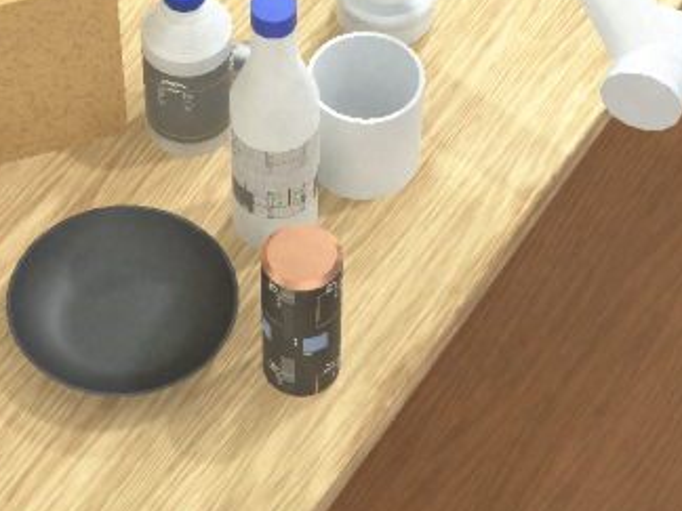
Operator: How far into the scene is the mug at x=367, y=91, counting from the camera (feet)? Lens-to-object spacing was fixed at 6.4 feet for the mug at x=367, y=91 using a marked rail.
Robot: 6.4 feet
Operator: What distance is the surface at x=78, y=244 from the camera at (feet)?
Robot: 6.2 feet
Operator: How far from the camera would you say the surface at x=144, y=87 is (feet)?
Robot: 6.3 feet
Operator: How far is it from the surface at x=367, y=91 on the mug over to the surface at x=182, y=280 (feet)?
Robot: 0.7 feet
